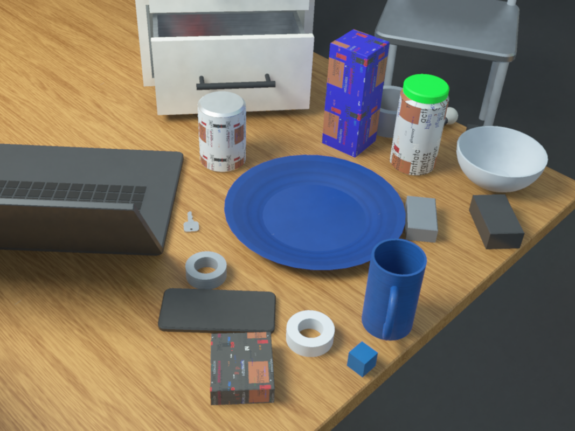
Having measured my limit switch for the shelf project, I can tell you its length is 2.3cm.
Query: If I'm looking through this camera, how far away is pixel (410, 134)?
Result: 111.6cm
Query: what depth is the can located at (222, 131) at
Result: 109.9cm
